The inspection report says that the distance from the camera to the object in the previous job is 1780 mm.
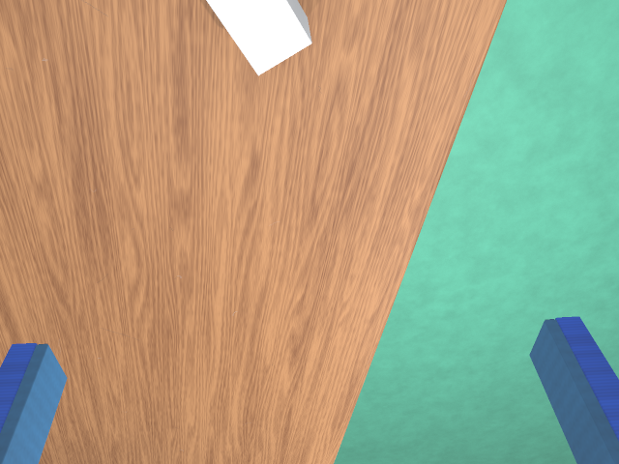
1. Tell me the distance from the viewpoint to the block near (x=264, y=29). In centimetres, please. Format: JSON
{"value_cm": 29.1}
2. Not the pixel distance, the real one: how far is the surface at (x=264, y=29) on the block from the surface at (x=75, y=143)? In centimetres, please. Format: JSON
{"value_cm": 17.5}
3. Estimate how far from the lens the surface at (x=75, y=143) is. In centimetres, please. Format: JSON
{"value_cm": 37.8}
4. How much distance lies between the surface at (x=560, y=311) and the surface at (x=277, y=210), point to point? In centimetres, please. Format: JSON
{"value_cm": 132.4}
